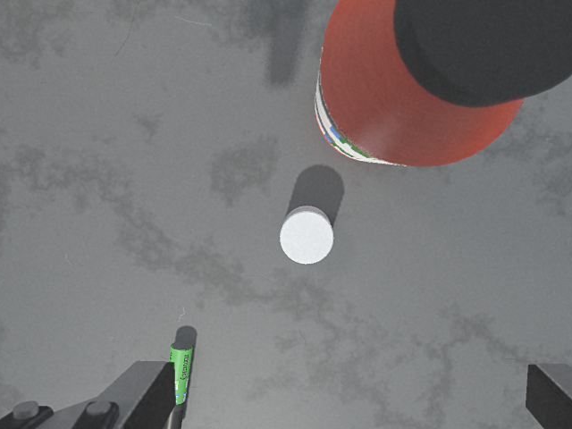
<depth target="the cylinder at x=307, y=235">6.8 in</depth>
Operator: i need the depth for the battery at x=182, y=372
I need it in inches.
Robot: 7.6 in
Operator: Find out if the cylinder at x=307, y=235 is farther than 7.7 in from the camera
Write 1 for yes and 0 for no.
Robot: 0
